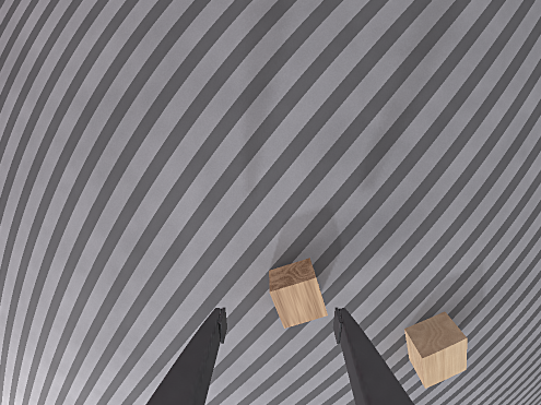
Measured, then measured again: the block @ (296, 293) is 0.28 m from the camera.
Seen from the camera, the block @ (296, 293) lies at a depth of 0.28 m.
